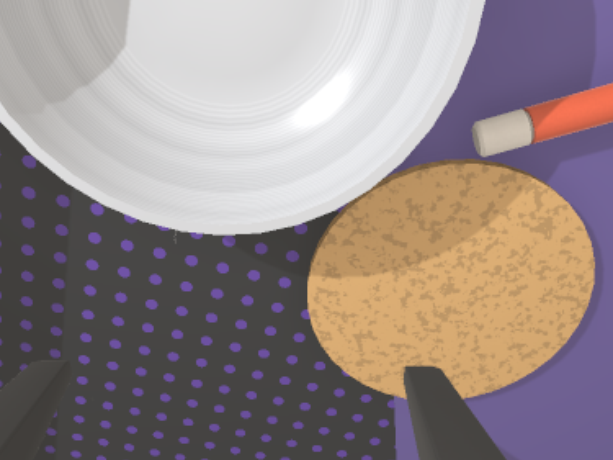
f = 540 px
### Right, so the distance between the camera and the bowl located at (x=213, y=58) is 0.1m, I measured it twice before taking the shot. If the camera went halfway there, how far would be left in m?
0.05

